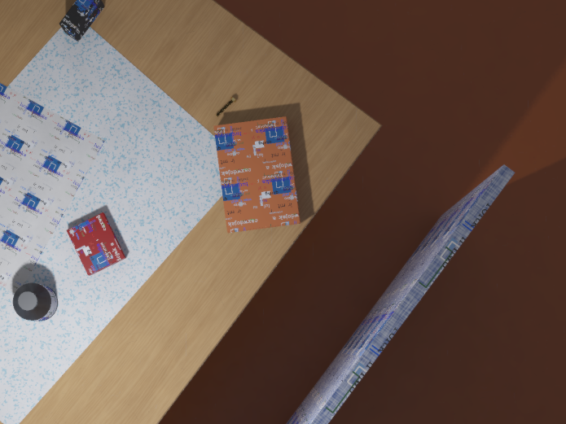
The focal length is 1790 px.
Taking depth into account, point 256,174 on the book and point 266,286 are 0.7 m apart.
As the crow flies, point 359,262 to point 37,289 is 0.95 m.
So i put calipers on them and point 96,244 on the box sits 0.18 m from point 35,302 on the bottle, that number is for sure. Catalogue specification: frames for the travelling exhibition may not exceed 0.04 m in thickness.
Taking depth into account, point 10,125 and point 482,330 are 1.16 m apart.
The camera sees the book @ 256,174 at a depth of 3.05 m.
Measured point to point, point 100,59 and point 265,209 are 0.39 m apart.
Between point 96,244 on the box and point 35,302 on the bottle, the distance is 0.18 m.
